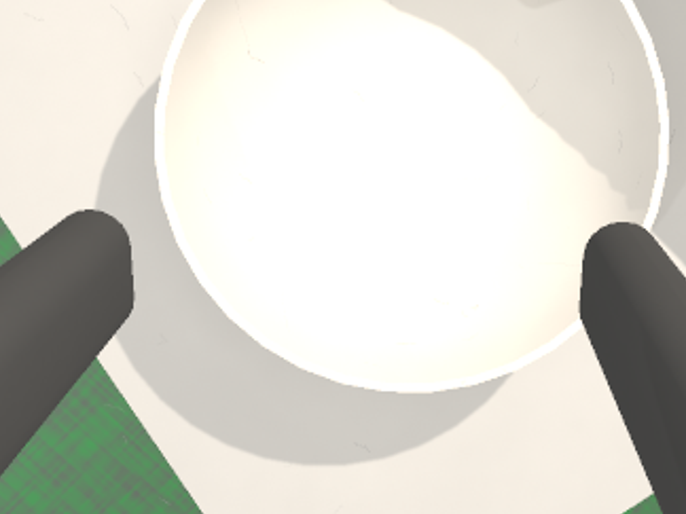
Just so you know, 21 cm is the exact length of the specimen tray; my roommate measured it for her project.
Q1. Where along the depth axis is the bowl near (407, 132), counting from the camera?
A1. 28.1 cm

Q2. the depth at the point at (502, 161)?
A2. 28.2 cm

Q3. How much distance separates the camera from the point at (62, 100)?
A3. 28.6 cm

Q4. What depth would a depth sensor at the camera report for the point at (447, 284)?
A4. 28.5 cm

